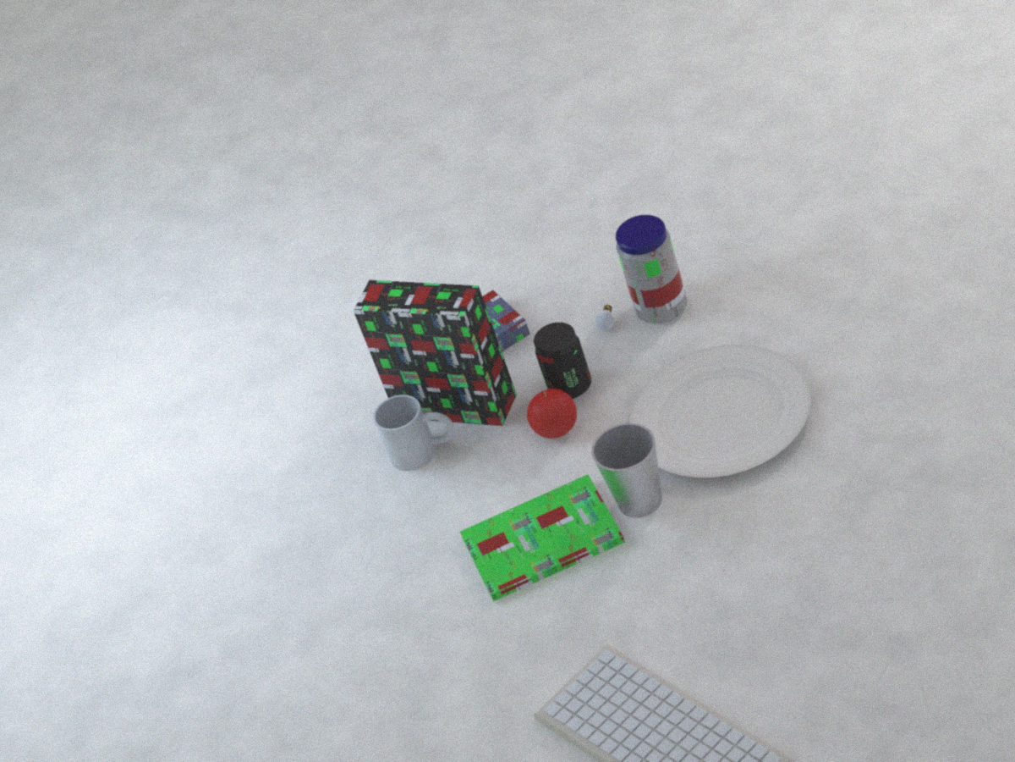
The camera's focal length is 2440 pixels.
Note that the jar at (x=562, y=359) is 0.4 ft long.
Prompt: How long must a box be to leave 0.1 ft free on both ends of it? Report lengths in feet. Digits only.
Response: 0.6

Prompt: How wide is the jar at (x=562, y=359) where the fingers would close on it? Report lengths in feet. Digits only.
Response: 0.2

